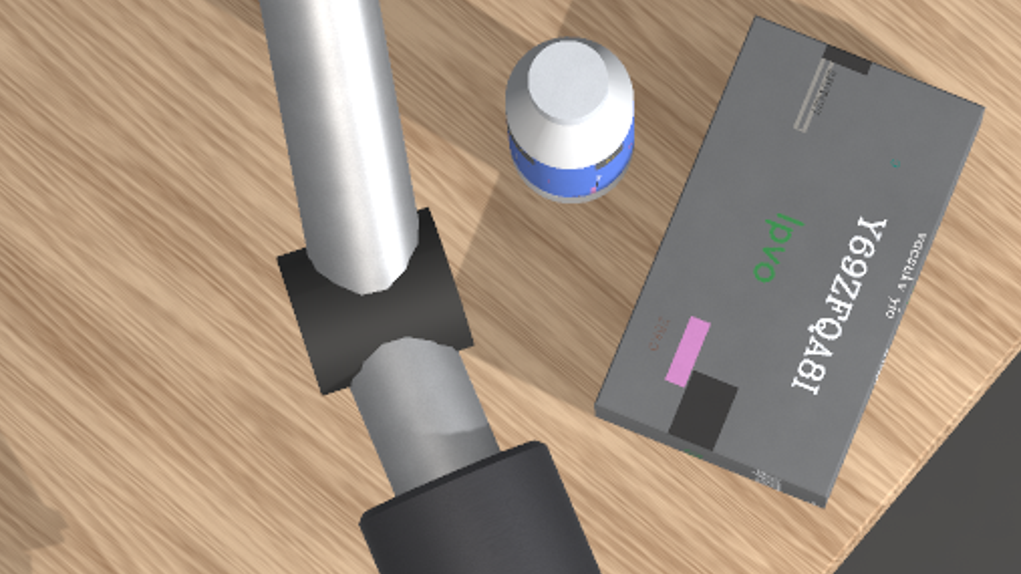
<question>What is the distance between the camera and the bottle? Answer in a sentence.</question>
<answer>The camera is 2.56 meters from the bottle.</answer>
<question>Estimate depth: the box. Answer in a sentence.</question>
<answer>Its depth is about 2.65 meters.</answer>
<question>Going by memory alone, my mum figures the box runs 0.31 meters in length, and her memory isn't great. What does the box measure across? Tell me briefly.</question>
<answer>Around 0.1 meters, I'd say.</answer>
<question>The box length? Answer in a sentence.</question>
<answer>It's about 0.17 meters long.</answer>
